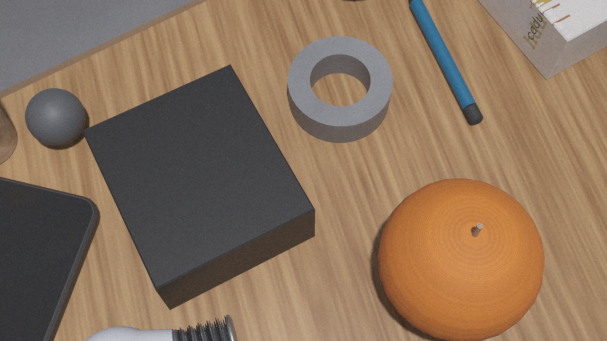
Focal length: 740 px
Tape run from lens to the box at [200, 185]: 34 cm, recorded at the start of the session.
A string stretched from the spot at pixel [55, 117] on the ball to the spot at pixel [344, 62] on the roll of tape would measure 15 cm.
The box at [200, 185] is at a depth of 34 cm.
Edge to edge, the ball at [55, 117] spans 3 cm.
